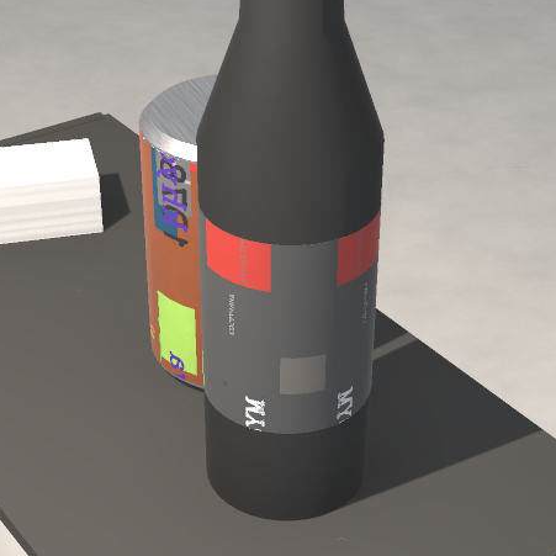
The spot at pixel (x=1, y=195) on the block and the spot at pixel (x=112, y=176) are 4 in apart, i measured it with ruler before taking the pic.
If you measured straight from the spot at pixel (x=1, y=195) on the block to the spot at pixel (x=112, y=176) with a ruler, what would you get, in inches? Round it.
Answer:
4
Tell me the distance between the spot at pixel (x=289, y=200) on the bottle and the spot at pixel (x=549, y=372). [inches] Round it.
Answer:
33
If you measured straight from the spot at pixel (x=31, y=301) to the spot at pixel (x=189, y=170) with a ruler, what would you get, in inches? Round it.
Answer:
7
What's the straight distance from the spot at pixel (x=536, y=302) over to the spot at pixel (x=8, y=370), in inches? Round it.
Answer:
33
